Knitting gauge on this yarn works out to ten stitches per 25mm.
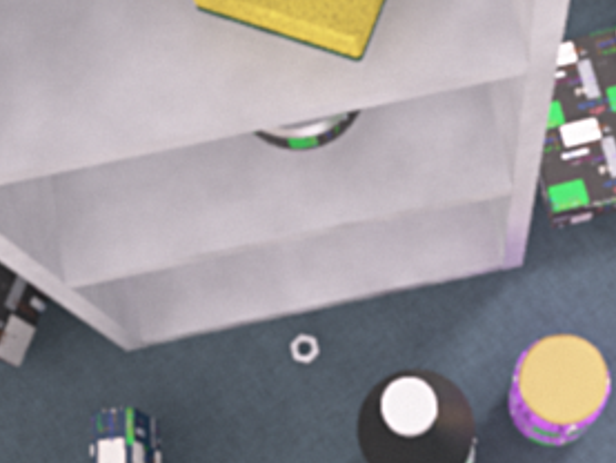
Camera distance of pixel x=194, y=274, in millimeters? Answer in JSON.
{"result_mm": 1102}
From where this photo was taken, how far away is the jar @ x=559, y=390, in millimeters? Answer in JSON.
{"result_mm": 934}
